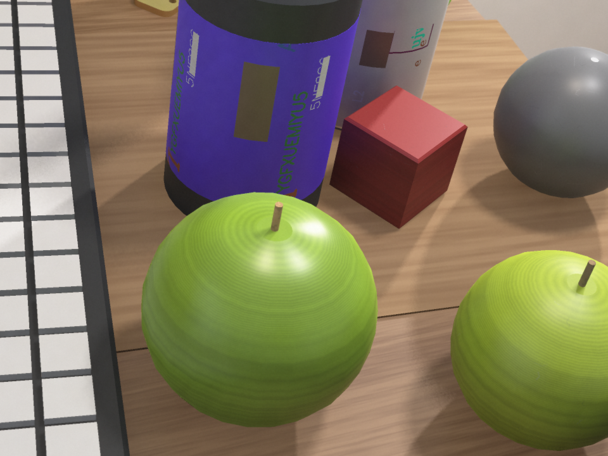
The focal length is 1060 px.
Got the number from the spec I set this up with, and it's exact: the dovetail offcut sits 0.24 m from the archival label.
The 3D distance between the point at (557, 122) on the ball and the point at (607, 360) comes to 0.14 m.
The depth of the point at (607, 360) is 0.34 m.
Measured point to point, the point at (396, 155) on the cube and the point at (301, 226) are 0.11 m apart.
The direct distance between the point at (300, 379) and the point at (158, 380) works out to 0.07 m.
